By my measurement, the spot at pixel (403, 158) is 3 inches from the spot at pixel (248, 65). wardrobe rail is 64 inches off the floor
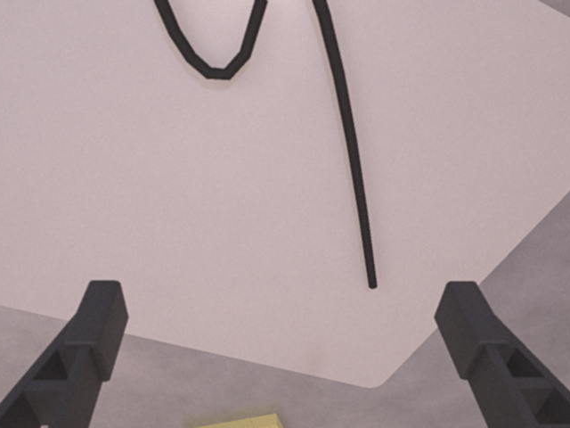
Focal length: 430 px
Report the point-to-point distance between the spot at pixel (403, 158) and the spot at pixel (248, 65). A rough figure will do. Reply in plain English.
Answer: 3 inches
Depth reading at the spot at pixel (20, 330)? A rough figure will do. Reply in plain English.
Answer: 9 inches.
